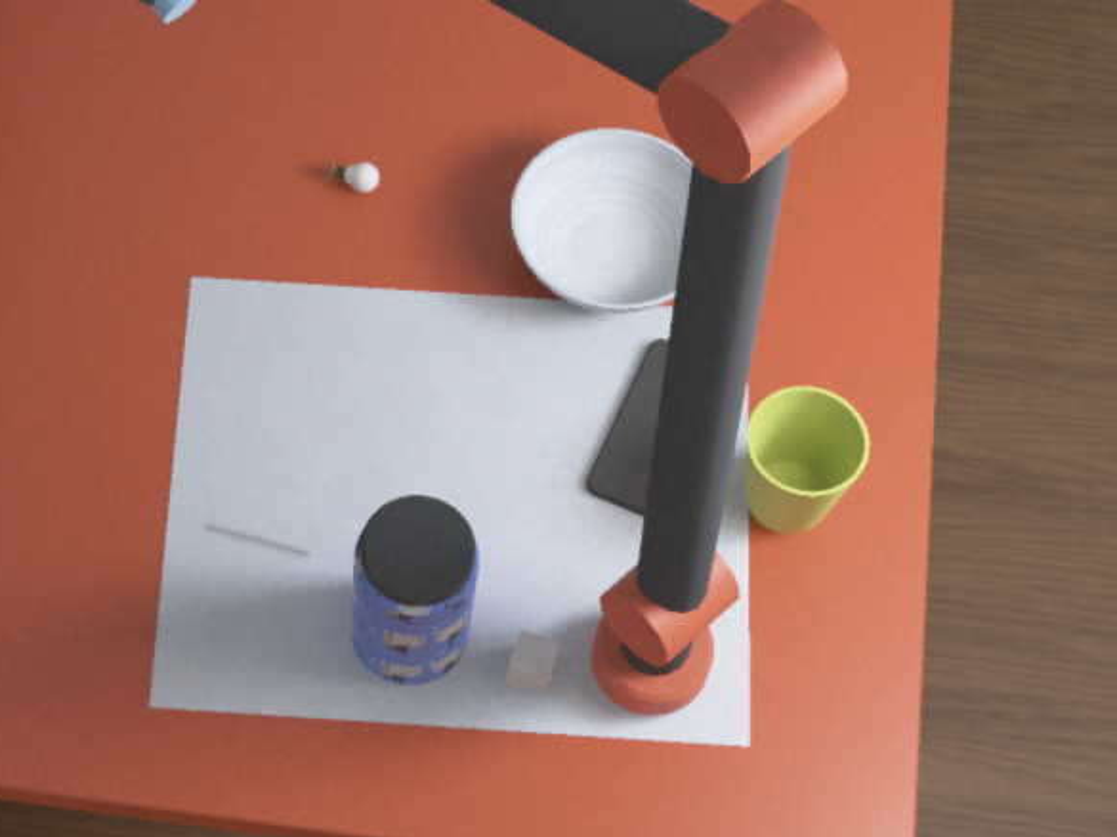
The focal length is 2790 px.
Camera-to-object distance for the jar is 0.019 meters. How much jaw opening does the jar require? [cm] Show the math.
0.019 meters can't be right, so I'll go by the picture.
Distance from the camera ≈ 191.6 cm
Opposite edges: (354, 581), (472, 598)
Span in the image = sqrt((472 - 354)^2 + (598 - 581)^2) = 119 px
Physical span = distance from the camera * span in the image / focal length = 191.6 * 119 / 2790 = 8.2 cm
